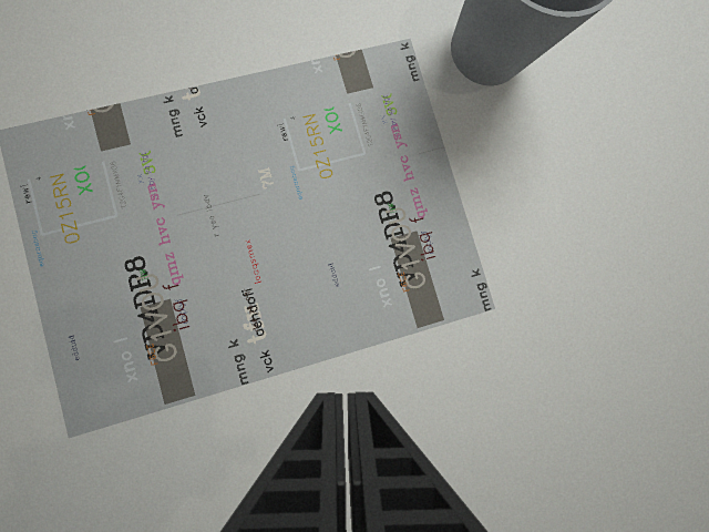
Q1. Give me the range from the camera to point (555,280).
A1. About 0.338 m

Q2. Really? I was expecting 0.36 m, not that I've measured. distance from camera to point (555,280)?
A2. About 0.338 m

